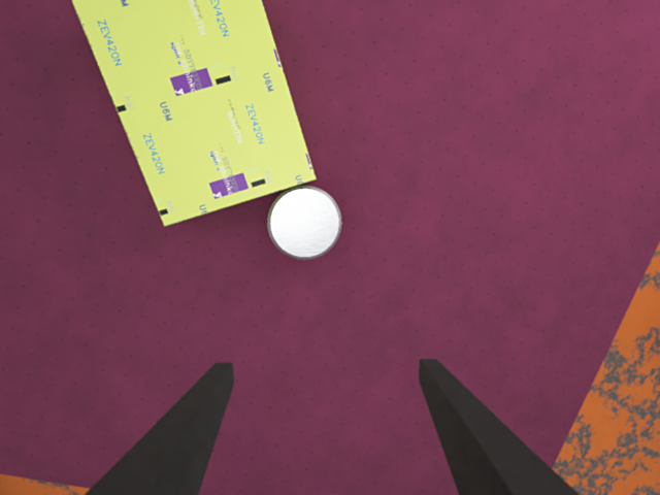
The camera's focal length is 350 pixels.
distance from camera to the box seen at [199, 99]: 34.4 cm
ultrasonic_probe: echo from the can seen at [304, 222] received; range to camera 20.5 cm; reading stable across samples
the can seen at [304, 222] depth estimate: 20.5 cm
